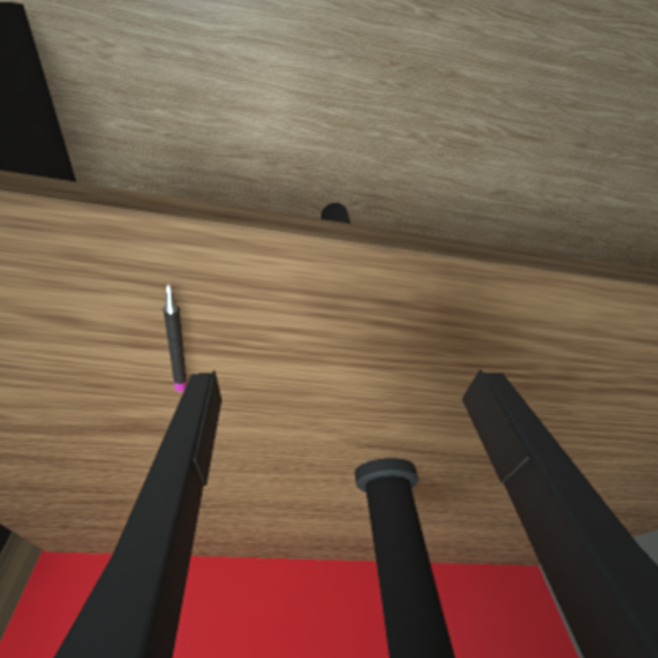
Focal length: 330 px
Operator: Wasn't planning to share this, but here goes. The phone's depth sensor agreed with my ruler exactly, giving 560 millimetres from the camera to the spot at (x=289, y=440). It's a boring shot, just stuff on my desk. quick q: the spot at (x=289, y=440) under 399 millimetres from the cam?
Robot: No.
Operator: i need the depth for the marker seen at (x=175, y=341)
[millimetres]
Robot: About 346 millimetres.
